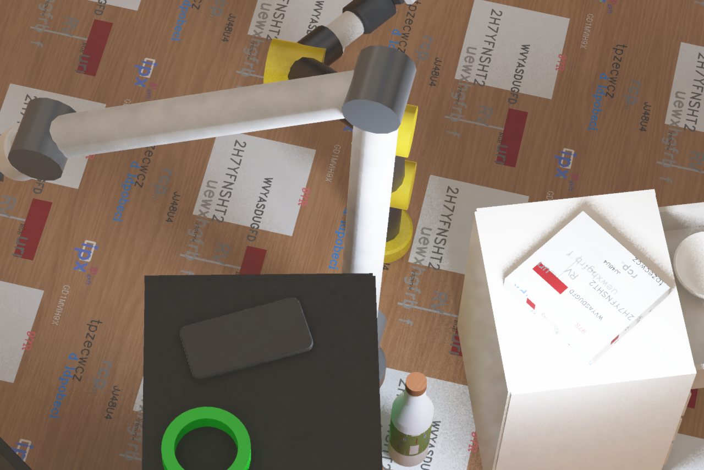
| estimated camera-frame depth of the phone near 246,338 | 9.7ft |
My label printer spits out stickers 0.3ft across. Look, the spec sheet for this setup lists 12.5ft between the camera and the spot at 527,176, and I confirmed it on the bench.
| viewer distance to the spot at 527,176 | 12.5ft |
